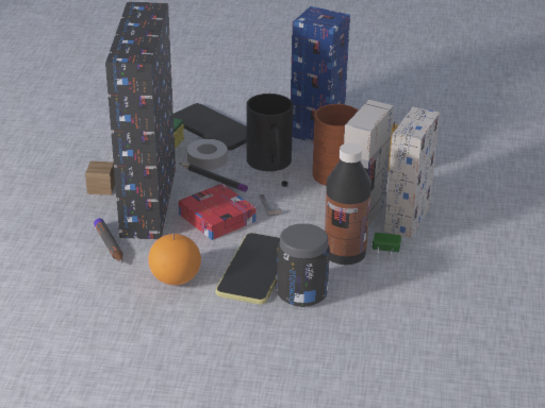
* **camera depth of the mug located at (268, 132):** 1.8 m
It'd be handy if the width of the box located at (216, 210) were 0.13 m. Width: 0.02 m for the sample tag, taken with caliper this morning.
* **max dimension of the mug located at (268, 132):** 0.12 m
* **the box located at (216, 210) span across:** 0.09 m
